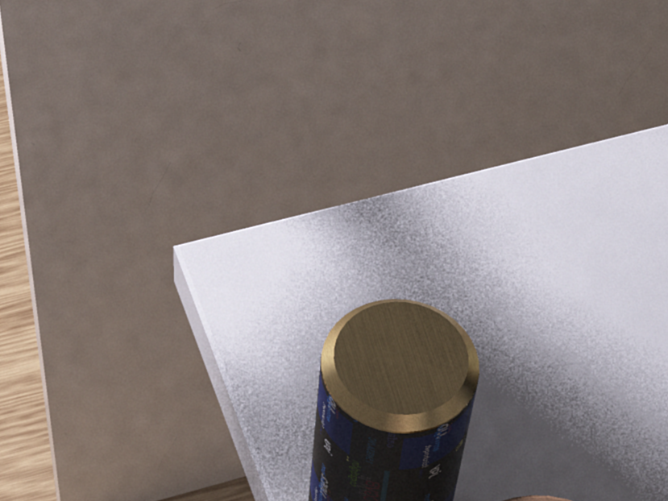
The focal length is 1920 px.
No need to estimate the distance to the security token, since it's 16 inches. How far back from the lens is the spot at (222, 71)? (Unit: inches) 51
